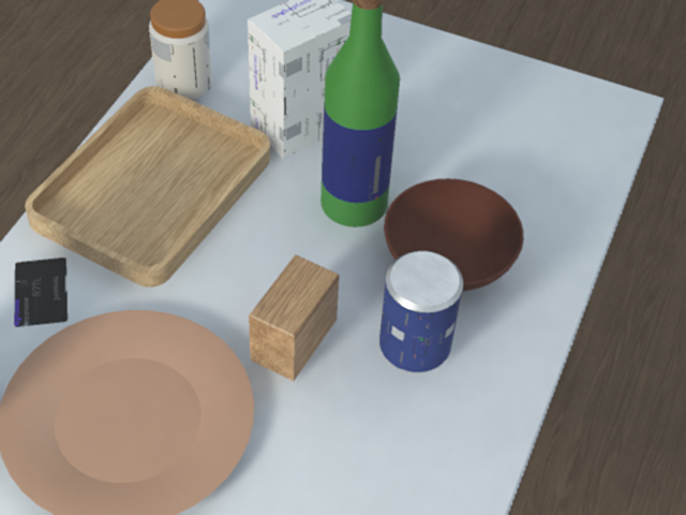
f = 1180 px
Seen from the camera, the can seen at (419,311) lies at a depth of 110.6 cm.
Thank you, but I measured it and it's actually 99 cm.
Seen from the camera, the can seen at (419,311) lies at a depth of 99 cm.
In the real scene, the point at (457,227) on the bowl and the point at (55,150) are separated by 103.3 cm, point to point.
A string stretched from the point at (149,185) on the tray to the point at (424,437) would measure 39 cm.
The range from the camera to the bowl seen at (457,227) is 117 cm.
